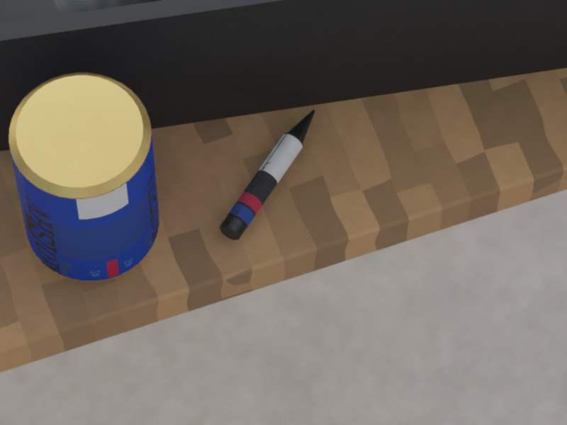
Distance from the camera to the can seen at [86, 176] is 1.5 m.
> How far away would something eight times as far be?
12 m
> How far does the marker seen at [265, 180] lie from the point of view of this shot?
1.62 m
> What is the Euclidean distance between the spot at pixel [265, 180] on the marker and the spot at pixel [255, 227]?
0.03 m
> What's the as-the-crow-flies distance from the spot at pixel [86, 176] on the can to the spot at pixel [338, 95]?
0.23 m
